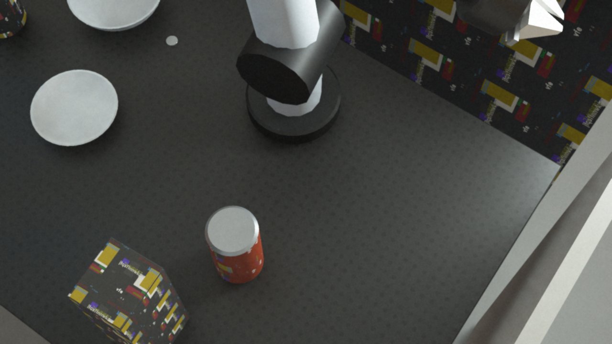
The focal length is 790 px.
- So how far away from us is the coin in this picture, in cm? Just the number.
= 122.6
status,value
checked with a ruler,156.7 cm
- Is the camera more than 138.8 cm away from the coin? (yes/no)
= yes
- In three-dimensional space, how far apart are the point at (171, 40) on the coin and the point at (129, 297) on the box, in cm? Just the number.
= 65.4
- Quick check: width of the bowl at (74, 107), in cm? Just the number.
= 16.1
